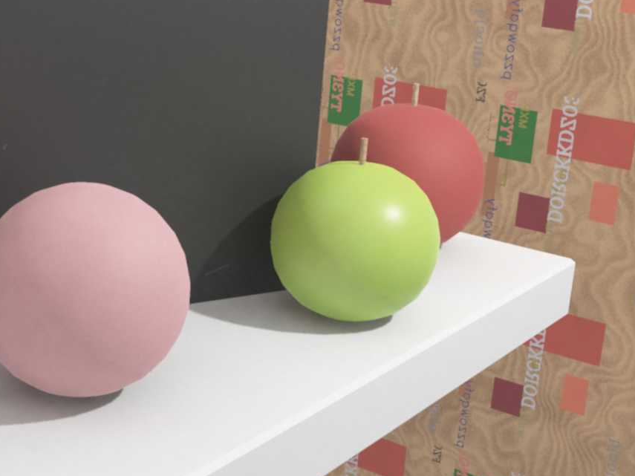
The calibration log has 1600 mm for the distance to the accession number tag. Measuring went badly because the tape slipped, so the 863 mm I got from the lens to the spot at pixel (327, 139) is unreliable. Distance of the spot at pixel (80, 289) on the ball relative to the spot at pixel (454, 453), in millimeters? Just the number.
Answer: 747
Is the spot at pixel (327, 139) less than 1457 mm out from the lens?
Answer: yes
